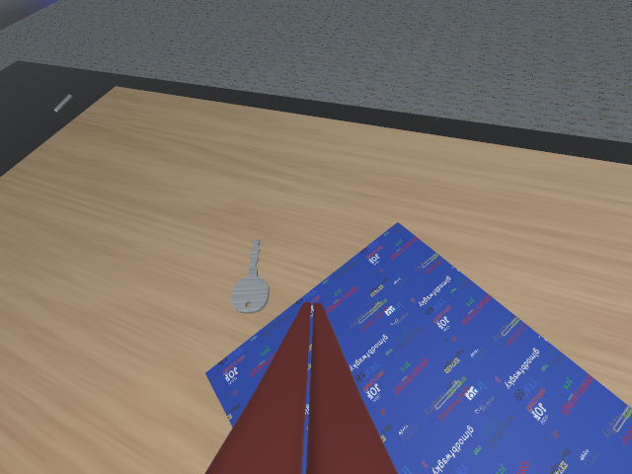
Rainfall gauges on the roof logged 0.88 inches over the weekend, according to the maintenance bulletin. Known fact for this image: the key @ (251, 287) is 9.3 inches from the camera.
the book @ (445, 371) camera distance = 6.9 inches
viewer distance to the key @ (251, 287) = 9.3 inches
